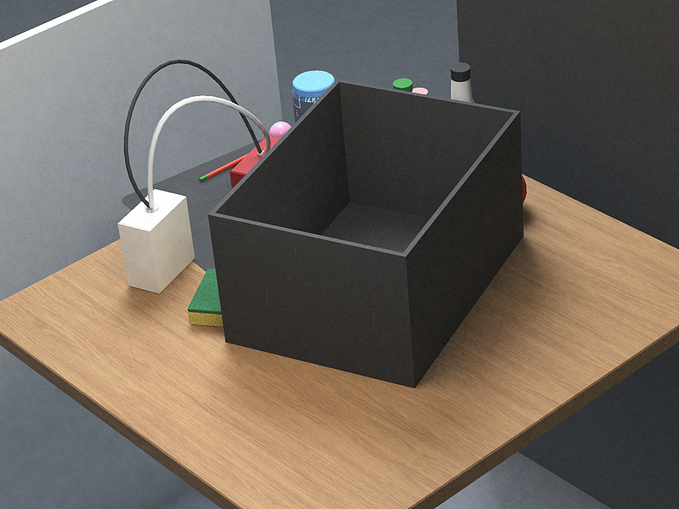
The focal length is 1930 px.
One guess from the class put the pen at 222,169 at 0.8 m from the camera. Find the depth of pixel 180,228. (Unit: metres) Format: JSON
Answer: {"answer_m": 2.9}
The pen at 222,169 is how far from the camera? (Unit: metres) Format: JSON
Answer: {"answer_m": 3.16}
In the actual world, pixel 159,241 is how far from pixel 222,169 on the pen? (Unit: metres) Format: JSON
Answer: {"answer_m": 0.34}
